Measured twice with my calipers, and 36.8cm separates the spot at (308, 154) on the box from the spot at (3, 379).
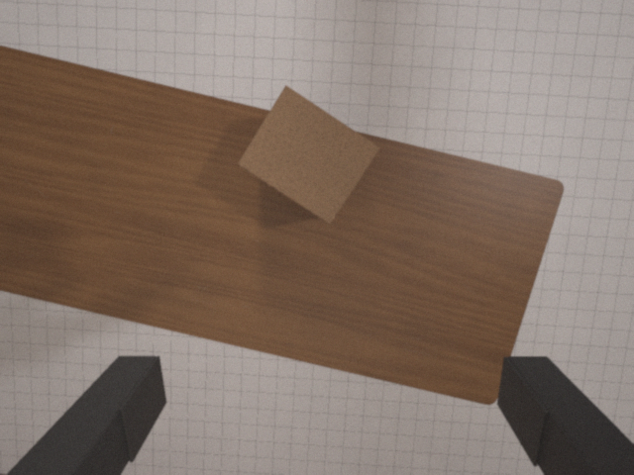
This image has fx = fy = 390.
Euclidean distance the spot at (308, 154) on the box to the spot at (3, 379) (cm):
36.8
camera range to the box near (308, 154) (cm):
25
